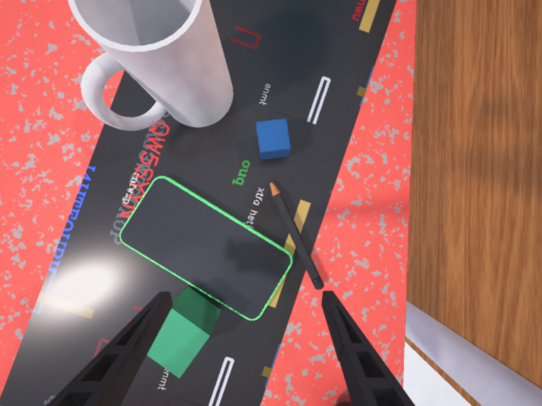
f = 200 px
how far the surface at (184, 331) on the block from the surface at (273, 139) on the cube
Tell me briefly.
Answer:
Around 16.8 centimetres, point to point.
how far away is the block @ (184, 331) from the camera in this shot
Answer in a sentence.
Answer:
It's about 15.4 centimetres away.
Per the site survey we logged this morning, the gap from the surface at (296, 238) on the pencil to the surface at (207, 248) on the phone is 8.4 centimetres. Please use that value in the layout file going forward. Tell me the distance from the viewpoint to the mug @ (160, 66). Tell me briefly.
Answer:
11.4 centimetres.
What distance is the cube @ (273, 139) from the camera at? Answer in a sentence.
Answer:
The depth is 17.3 centimetres.
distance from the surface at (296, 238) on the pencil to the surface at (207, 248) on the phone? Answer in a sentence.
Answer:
I get 8.4 centimetres.
